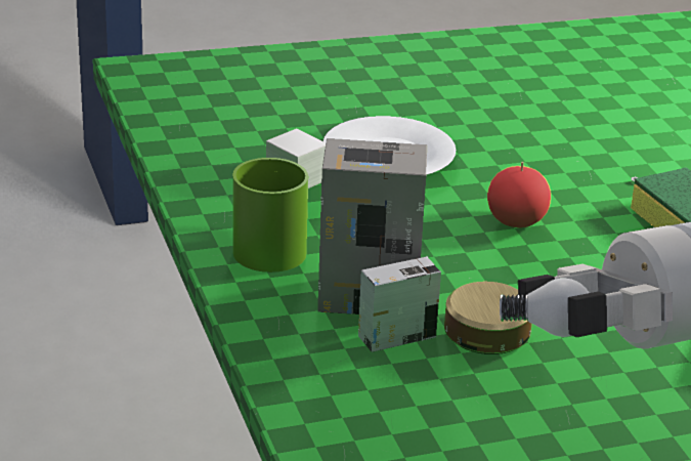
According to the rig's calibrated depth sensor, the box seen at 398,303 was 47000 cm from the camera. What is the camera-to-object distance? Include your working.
47000 cm can't be right, so I'll go by the picture.
Physical size ~ 7.6 cm
Edges: (360, 312), (438, 296)
Size in the image = sqrt((438 - 360)**2 + (312 - 296)**2) = 80 px
Focal length ~ 1720 px
Depth = focal length * physical size / size in the image = 1720 * 7.6 / 80 = 163.4 cm
